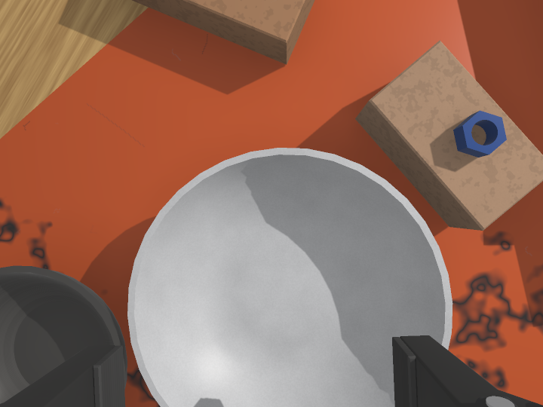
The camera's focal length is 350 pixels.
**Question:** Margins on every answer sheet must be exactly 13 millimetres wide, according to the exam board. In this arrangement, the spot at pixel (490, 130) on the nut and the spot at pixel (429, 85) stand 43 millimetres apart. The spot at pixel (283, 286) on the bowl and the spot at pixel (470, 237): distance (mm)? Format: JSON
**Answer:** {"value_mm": 137}

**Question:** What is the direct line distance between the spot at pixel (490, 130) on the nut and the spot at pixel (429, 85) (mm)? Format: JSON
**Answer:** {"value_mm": 43}

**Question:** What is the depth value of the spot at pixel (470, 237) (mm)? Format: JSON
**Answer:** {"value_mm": 252}

